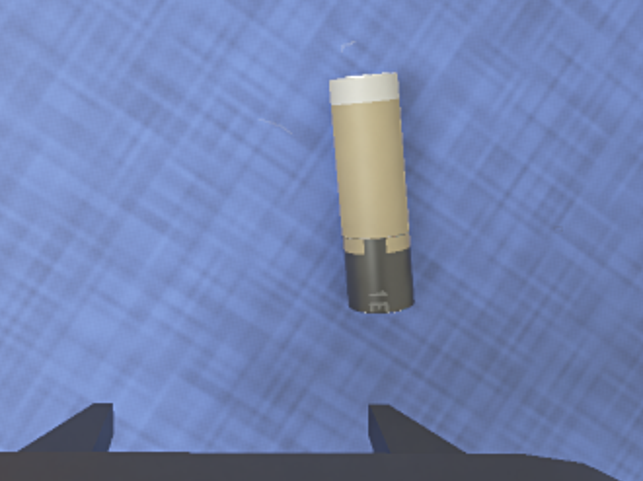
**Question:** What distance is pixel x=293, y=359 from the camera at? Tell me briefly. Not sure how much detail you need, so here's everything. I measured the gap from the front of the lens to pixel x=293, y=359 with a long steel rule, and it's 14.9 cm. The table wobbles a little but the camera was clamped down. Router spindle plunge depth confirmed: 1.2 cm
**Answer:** Depth: 14.9 cm.

